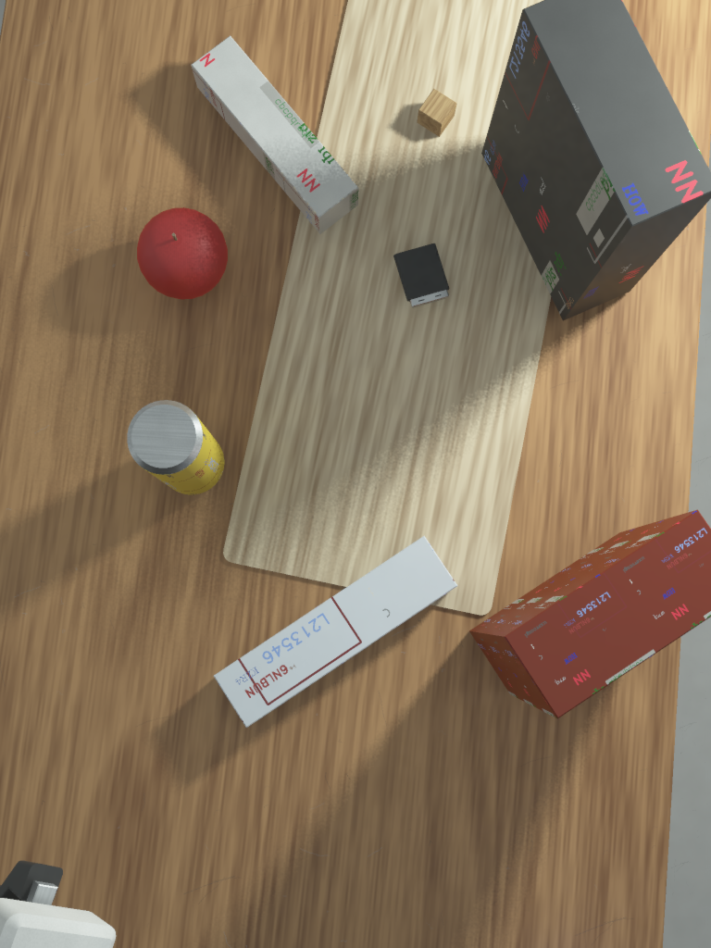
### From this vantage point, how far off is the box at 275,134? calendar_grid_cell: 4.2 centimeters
84.8 centimeters.

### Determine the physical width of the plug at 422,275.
3.7 centimeters.

